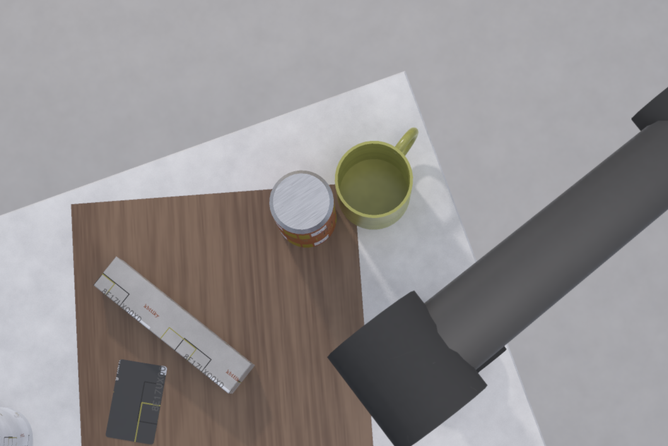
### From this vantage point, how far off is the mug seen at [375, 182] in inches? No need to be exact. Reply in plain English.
The depth is 57 inches.

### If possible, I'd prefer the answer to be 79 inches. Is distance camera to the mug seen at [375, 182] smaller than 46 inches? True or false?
false

